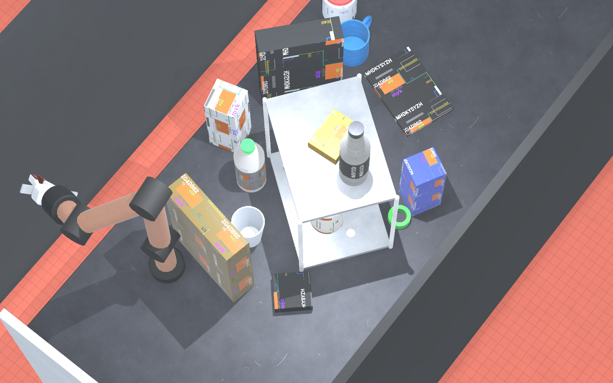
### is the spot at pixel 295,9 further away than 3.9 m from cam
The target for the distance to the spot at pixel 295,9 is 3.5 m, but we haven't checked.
yes

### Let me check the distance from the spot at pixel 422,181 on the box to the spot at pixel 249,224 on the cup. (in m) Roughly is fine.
0.4 m

